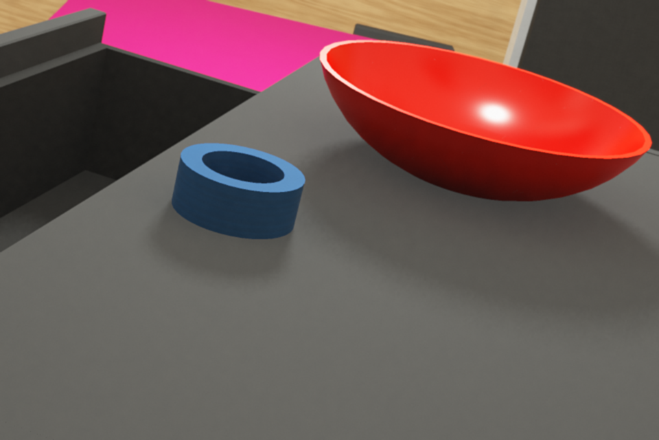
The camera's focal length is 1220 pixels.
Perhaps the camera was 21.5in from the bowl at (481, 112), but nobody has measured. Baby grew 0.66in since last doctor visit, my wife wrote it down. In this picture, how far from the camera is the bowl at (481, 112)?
25.2in
